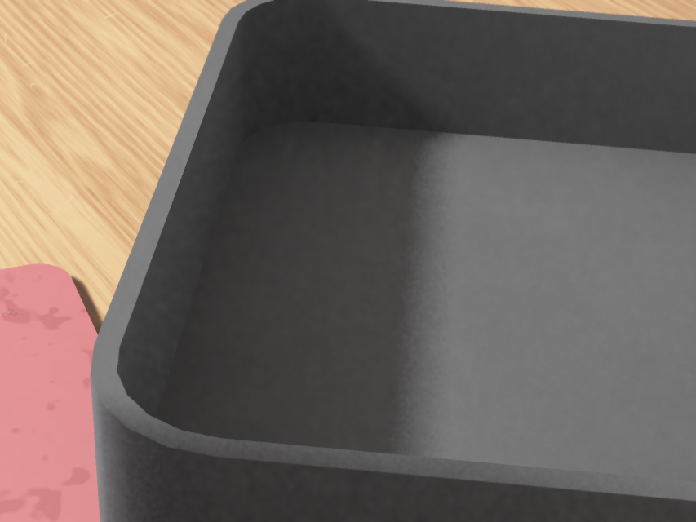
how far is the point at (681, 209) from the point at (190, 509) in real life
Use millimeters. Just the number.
189

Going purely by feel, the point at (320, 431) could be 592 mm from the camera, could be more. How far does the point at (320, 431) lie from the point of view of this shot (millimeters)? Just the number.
279

